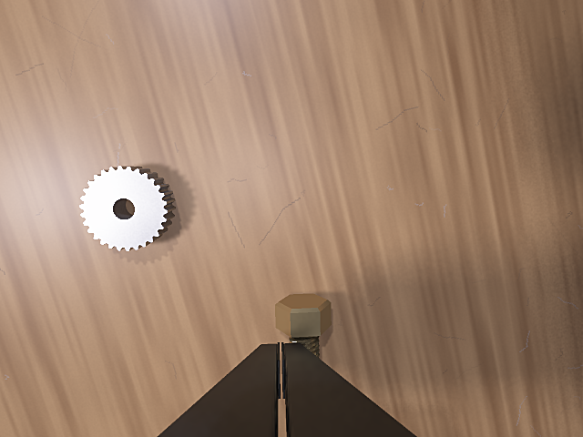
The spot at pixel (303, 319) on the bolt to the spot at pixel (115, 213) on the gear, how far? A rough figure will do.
8 cm
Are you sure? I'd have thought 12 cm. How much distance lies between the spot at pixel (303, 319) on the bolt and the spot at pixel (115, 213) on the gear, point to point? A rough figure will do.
8 cm
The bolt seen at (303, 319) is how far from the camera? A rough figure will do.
14 cm
